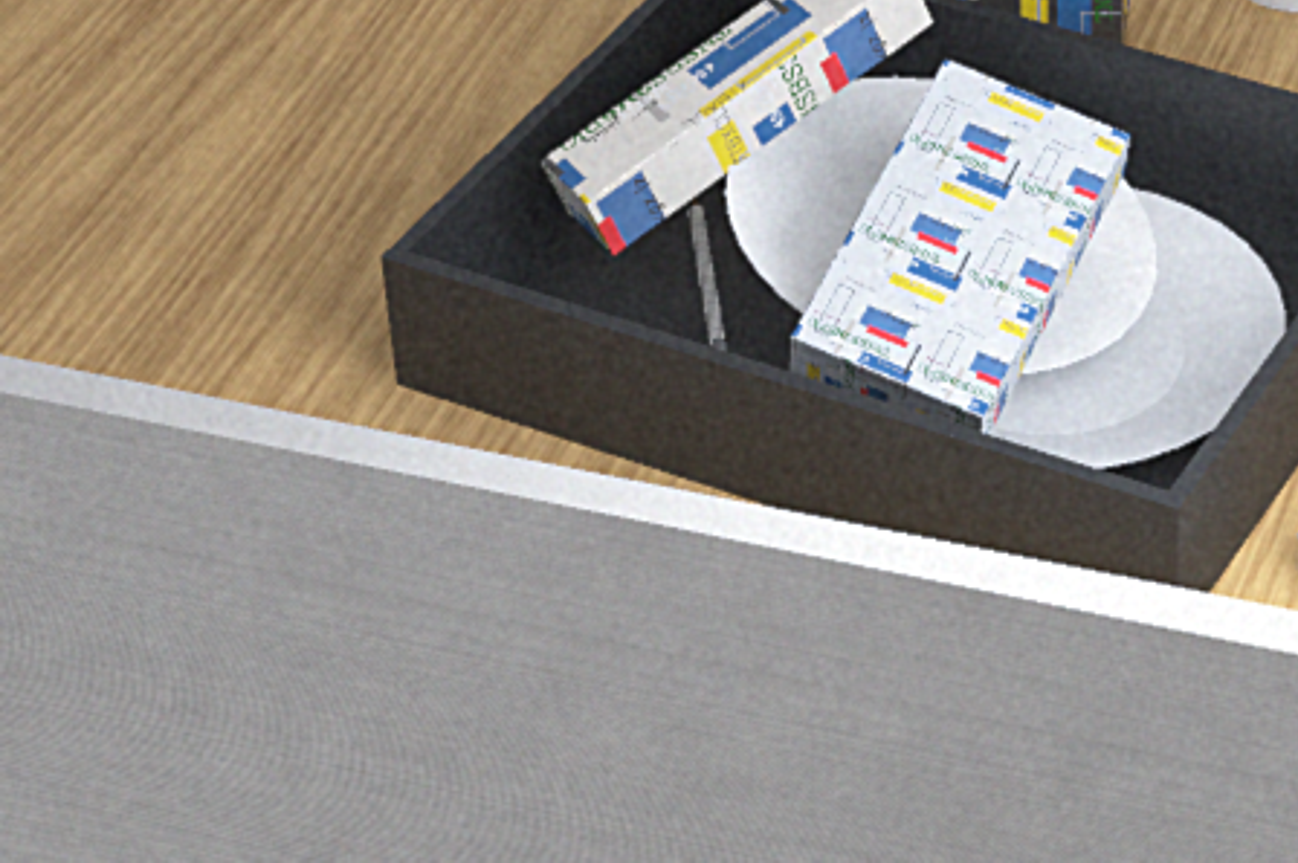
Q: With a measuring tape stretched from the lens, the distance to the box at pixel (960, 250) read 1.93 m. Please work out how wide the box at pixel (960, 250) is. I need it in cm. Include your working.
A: Distance ≈ 193.0 cm (as stated)
Opposite edges: (863, 203), (1056, 303)
Span in pixels = √((1056 - 863)² + (303 - 203)²) = 217 px
Focal length ≈ 4320 px
Actual span = distance · span in pixels / focal length = 193.0 · 217 / 4320 = 9.7 cm
